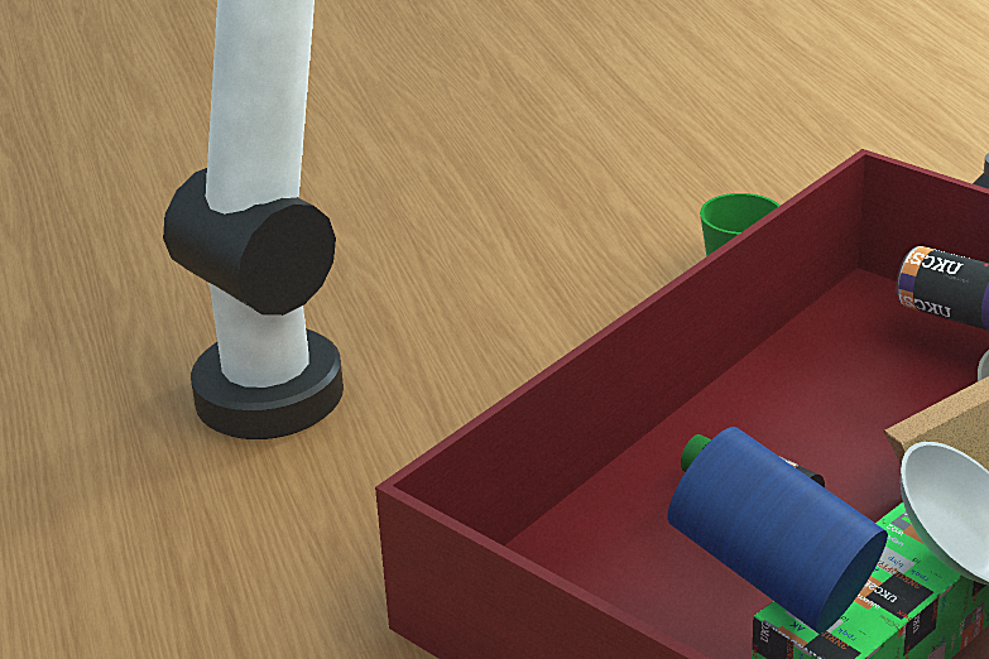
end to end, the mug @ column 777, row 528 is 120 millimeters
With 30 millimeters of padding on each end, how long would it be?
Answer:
180 millimeters
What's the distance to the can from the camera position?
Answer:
about 1299 millimeters
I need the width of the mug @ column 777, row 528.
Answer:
about 67 millimeters
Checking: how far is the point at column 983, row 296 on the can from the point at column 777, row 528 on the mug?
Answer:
about 423 millimeters
